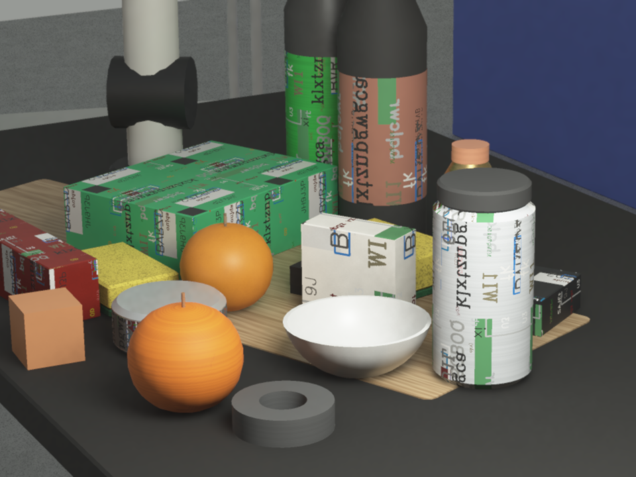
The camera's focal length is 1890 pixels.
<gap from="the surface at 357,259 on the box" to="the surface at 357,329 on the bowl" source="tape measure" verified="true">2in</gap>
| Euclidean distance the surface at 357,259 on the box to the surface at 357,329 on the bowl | 2in |
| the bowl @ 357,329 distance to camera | 47in |
